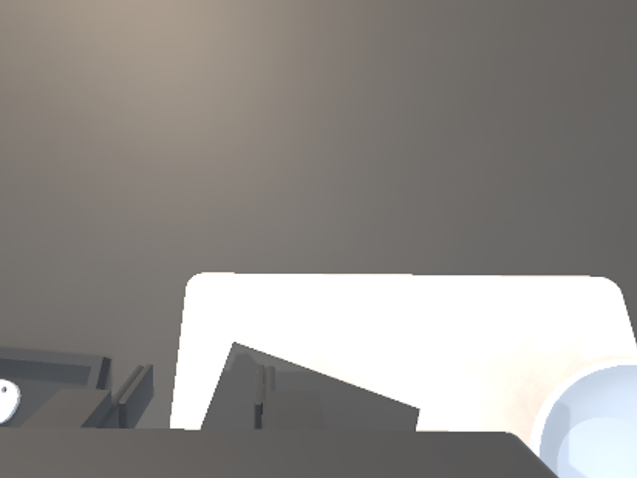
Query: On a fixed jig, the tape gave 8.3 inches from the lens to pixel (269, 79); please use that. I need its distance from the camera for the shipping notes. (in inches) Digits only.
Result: 8.3
